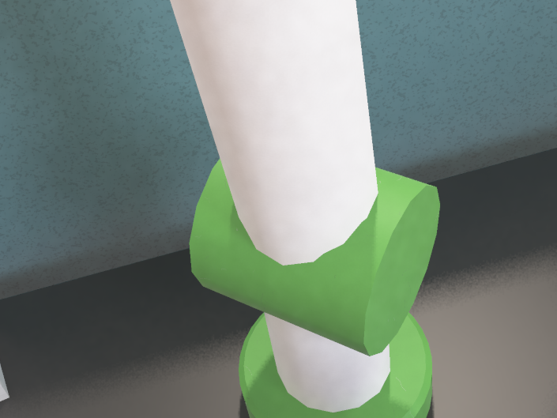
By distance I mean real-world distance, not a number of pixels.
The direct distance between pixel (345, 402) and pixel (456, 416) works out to 3 in.
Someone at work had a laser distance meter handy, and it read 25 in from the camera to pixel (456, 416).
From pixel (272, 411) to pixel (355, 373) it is 3 in.
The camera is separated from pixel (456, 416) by 25 in.
